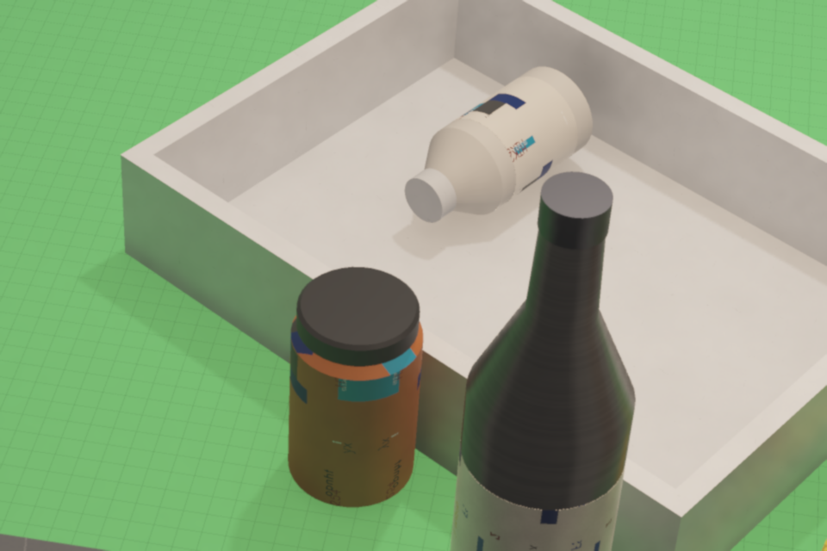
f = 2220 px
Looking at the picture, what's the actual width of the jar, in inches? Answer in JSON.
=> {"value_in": 2.6}
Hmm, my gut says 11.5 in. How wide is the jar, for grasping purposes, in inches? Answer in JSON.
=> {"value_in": 2.6}
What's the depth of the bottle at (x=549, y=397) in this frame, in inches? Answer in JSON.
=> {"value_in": 37.6}
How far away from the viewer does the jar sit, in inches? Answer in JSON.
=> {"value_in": 43.9}
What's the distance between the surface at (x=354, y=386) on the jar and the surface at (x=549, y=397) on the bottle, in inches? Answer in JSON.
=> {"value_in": 7.2}
